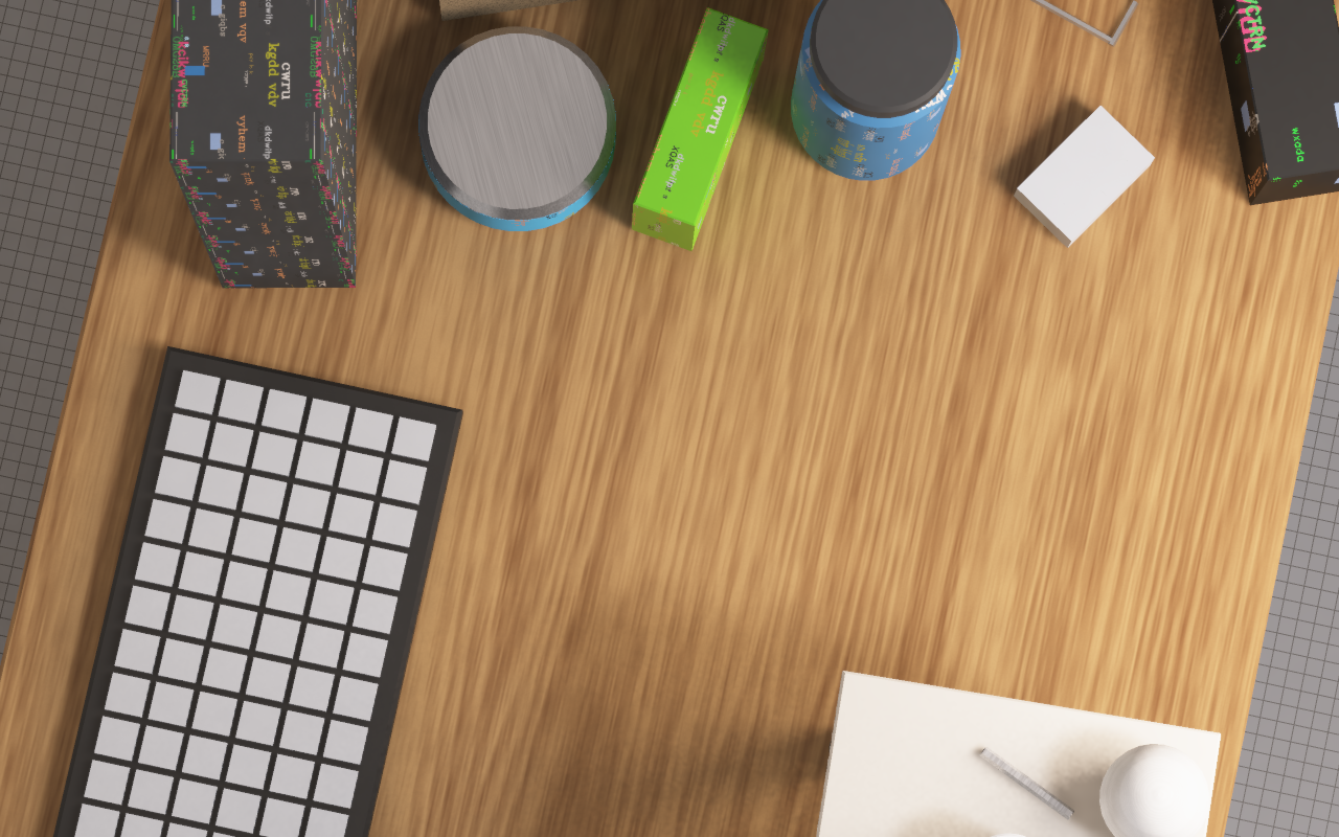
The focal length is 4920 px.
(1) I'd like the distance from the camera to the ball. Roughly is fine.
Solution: 1.9 metres
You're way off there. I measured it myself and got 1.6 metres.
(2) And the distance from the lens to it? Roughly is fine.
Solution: 1.6 metres
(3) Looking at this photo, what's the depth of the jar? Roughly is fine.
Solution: 1.7 metres
